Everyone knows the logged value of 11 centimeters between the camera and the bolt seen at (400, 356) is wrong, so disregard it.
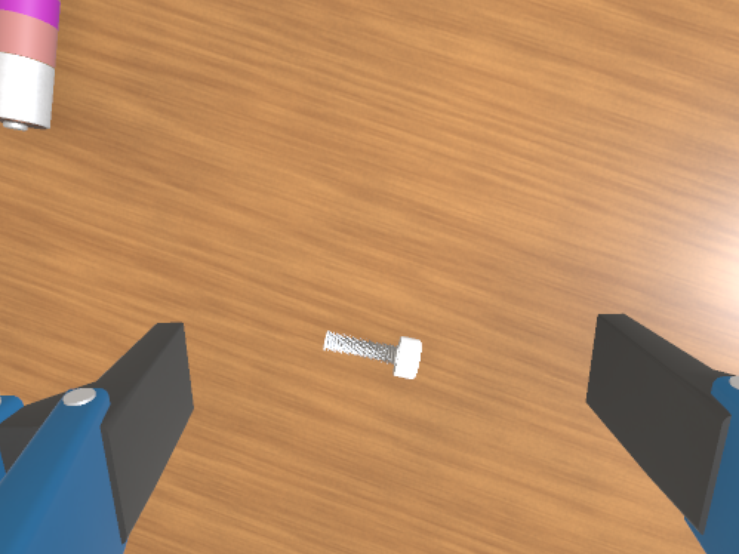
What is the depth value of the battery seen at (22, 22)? 11.1 centimeters
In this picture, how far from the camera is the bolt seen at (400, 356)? 12 centimeters
